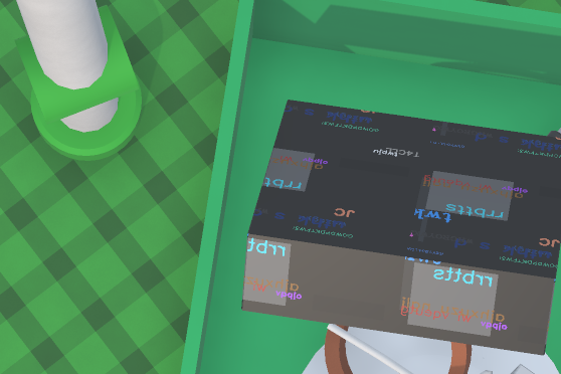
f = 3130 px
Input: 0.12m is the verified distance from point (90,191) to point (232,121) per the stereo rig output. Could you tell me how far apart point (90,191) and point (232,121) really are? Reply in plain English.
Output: The segment joining point (90,191) and point (232,121) has a length of 0.12m.
